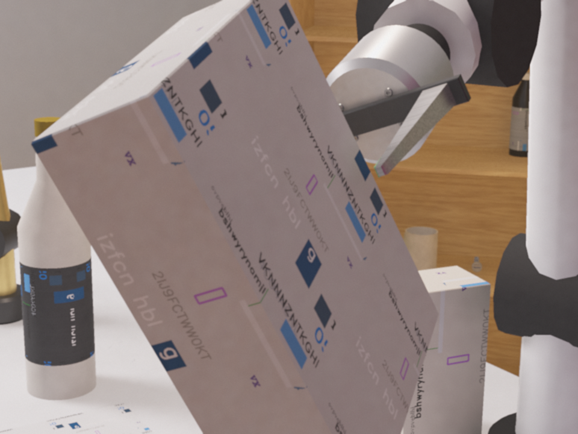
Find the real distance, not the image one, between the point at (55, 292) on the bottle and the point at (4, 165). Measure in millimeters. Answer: 3199 millimetres
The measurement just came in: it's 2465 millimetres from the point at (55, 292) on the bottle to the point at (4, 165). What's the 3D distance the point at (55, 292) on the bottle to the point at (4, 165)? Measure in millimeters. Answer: 2465 millimetres
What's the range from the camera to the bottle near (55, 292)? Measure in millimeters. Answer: 873 millimetres
